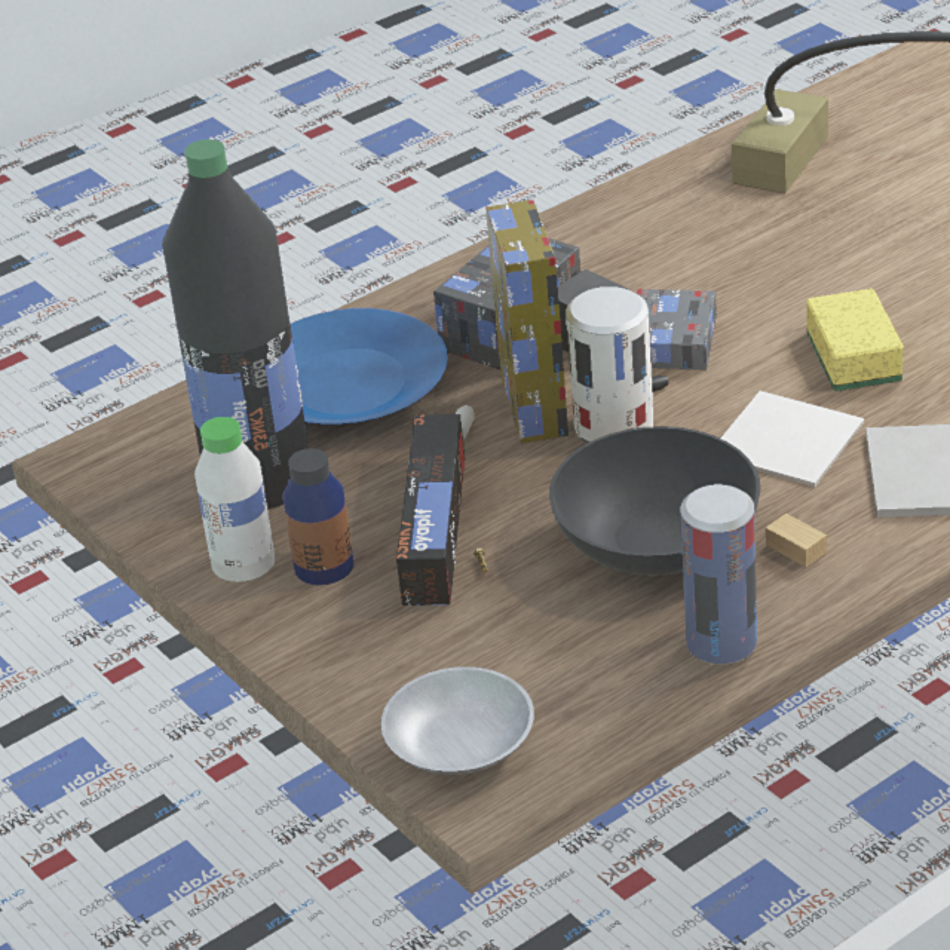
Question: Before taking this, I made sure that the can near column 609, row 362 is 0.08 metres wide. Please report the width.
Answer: 0.08 metres

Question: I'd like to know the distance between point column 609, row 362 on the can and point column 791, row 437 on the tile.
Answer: ~0.21 metres

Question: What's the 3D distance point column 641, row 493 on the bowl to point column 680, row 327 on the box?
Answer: ~0.27 metres

